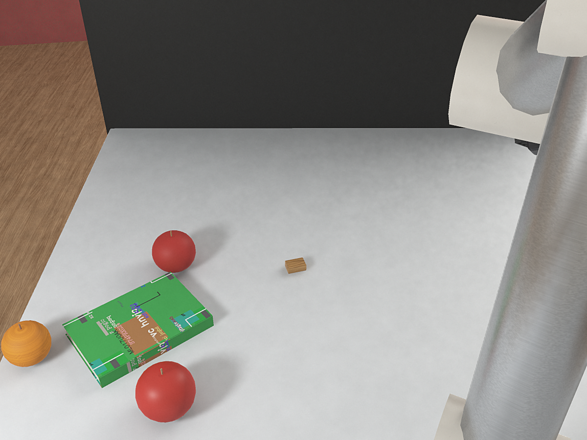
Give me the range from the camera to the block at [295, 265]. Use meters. 1.091 metres
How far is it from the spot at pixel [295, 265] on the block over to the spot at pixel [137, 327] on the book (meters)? 0.295 metres
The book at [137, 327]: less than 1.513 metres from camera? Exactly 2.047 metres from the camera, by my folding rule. No
